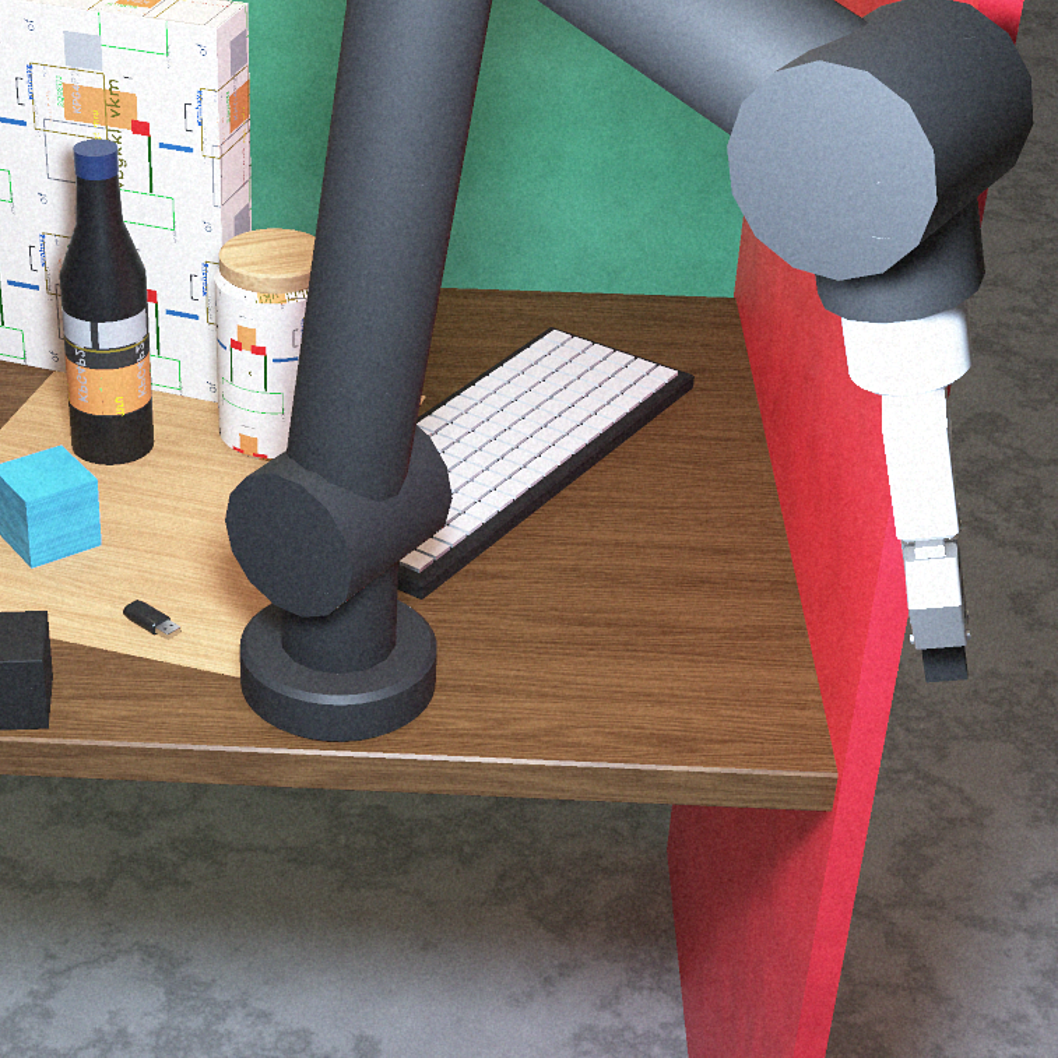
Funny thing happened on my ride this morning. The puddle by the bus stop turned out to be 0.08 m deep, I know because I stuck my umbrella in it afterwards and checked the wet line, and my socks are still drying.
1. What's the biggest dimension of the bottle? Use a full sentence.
The longest visible dimension of the bottle is 0.24 m.
